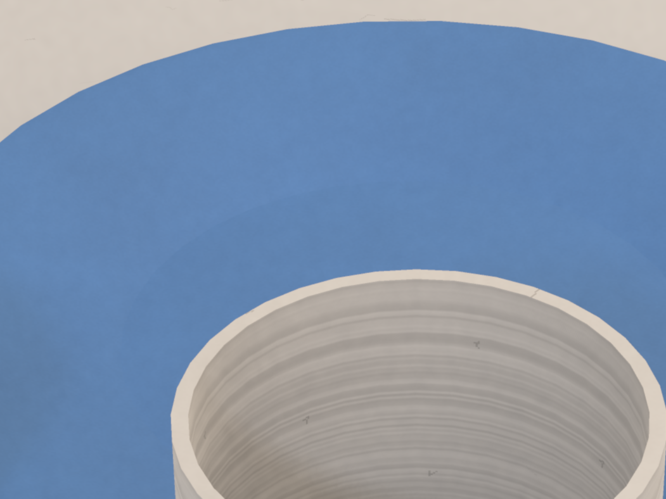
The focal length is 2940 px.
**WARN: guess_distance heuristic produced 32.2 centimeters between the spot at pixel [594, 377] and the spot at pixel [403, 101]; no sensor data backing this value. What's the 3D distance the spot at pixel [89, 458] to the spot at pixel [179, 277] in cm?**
About 8.1 centimeters.

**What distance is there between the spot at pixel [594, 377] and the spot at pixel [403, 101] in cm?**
About 25.2 centimeters.

